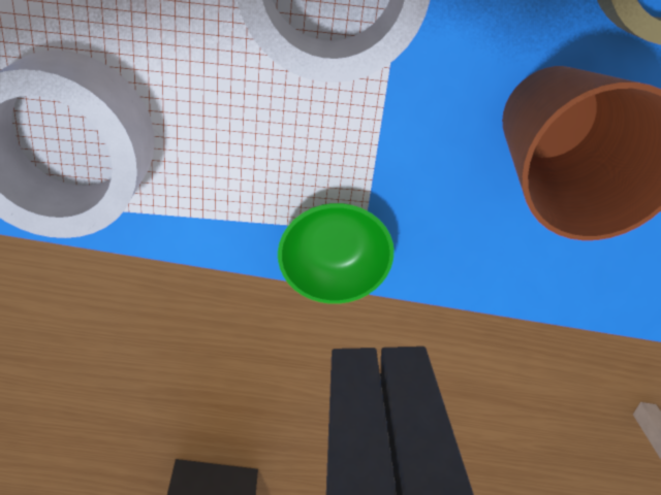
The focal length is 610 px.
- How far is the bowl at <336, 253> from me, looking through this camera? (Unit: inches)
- 17.6 inches
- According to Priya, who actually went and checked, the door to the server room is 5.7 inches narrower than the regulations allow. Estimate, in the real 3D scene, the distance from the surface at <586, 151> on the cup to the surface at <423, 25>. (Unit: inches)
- 5.3 inches
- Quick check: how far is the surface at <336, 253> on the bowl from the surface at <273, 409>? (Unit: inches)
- 48 inches
